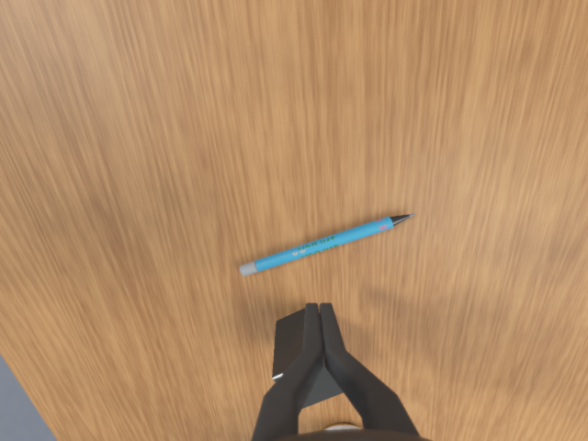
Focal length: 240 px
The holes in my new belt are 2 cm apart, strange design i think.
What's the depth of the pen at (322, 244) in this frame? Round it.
~15 cm
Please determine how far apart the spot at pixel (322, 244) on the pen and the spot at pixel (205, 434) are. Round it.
~22 cm
